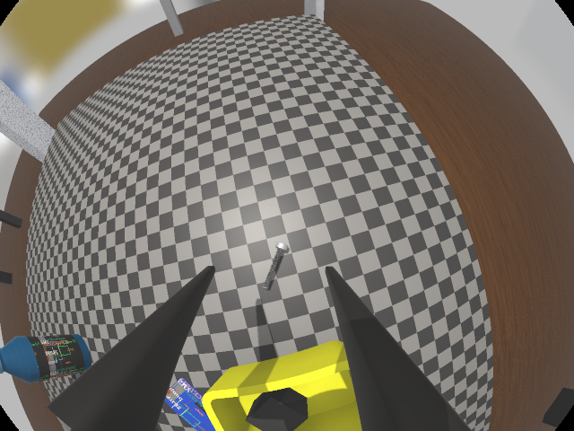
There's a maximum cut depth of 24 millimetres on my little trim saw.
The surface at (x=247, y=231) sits 212 millimetres from the camera.
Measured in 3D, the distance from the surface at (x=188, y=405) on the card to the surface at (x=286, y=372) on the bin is 145 millimetres.
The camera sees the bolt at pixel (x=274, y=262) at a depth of 193 millimetres.
